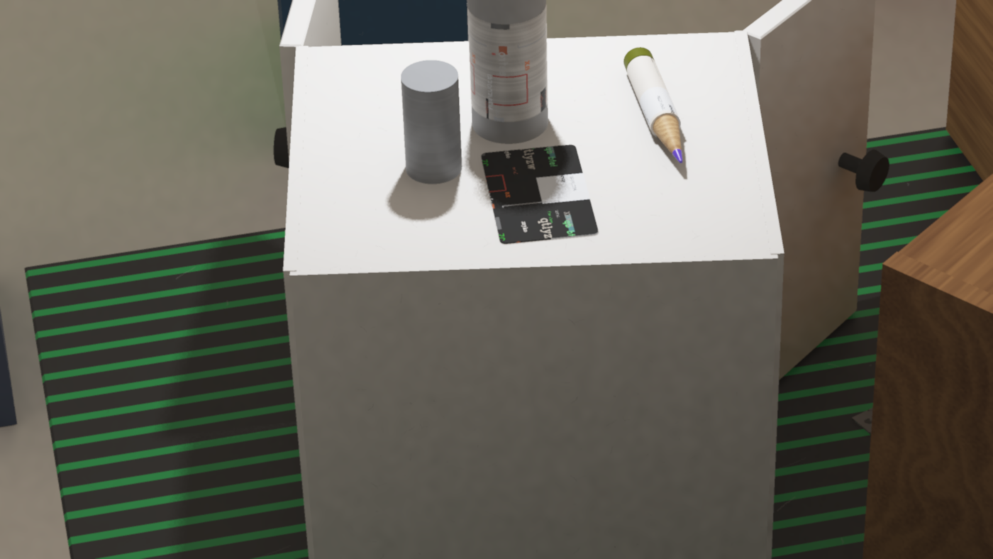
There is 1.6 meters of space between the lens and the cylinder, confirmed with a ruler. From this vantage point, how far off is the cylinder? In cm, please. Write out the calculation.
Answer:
Distance = 160.0 cm (given)
There's nothing to calculate: the depth is 160.0 cm.
